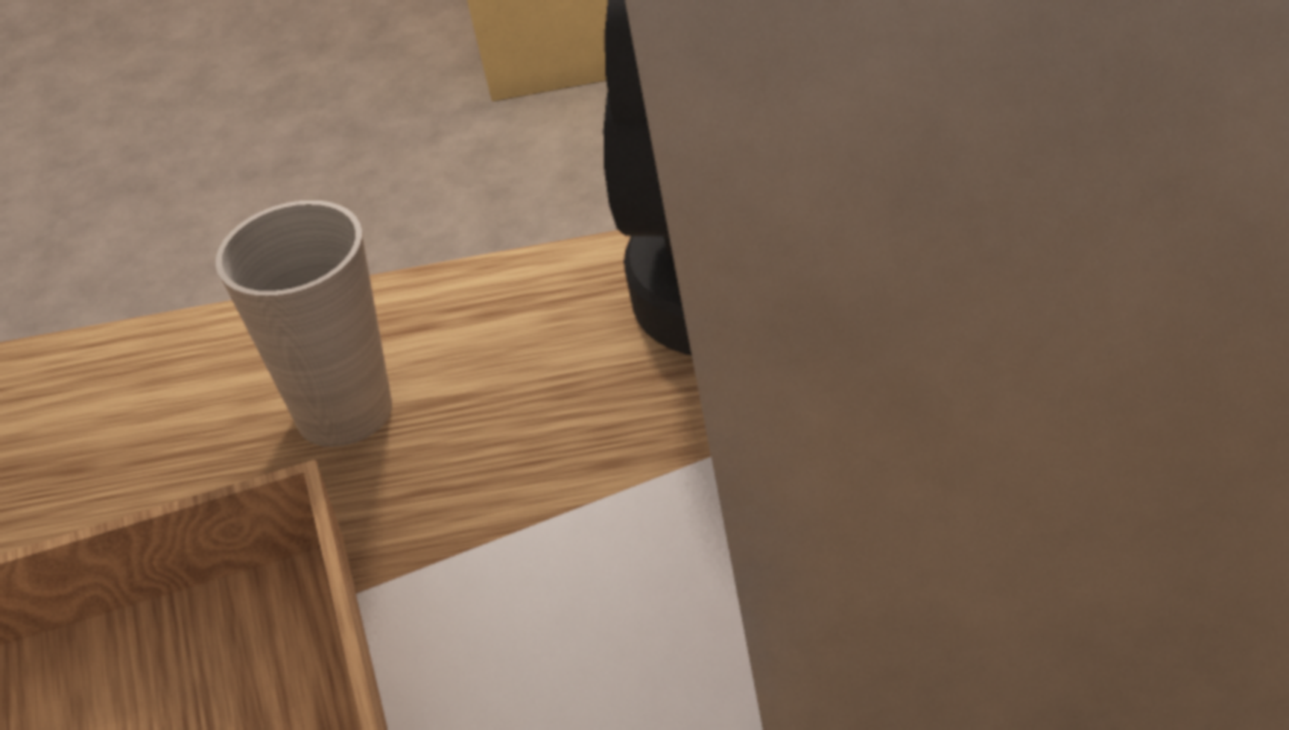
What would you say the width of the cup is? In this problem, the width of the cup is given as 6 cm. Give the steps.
Actual size ~ 6.0 cm (given)
Answer: 6.0 cm
